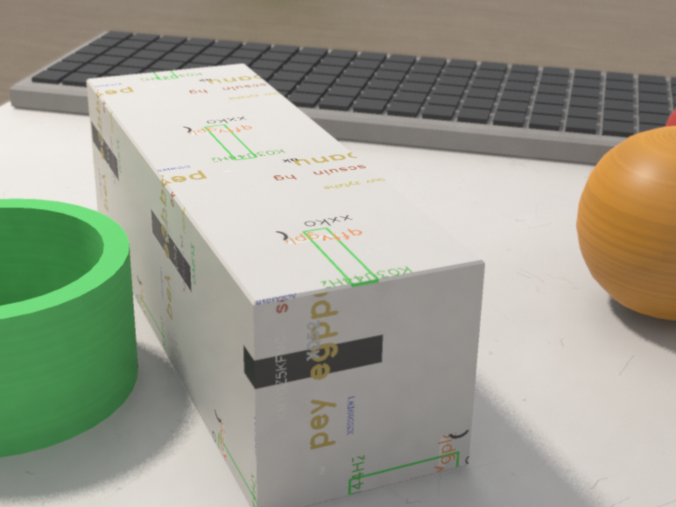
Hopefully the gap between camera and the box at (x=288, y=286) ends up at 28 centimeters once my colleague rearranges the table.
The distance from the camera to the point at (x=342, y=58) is 68.9 centimeters.
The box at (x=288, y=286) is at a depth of 29.5 centimeters.
